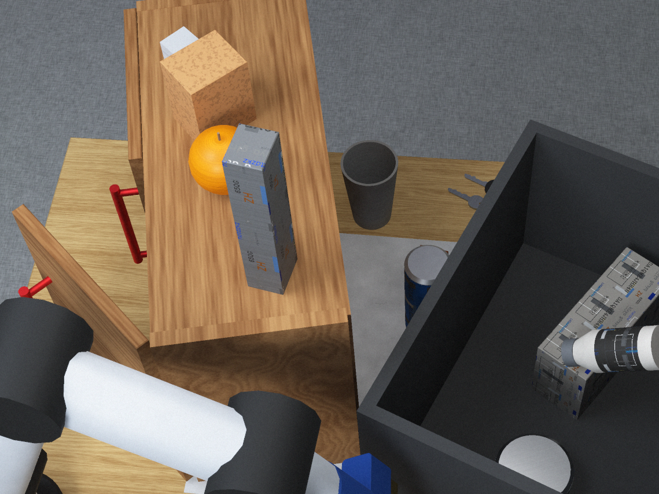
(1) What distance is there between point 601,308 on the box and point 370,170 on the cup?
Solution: 34.6 centimetres
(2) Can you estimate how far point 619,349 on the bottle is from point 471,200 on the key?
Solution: 37.5 centimetres
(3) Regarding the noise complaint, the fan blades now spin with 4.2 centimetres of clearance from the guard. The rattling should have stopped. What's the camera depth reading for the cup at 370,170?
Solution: 158.2 centimetres
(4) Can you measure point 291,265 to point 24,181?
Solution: 143.2 centimetres
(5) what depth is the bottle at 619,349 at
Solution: 129.7 centimetres
